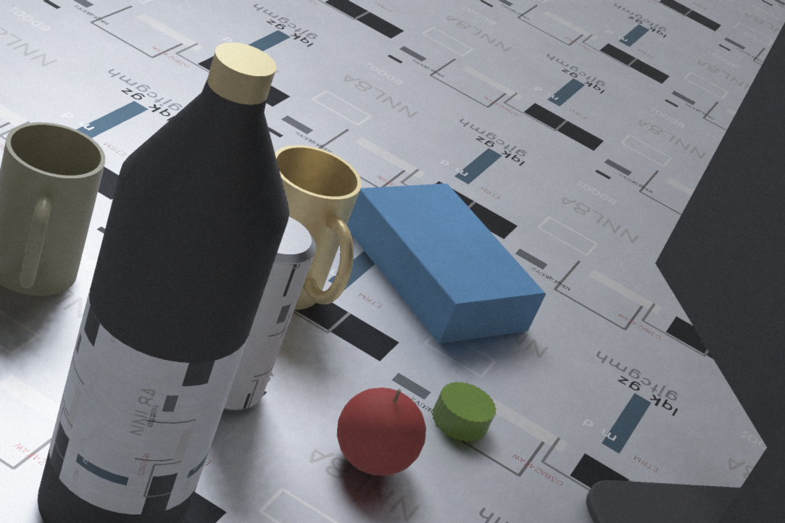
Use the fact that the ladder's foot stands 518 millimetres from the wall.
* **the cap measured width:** 41 millimetres
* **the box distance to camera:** 1113 millimetres
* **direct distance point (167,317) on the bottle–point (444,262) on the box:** 427 millimetres
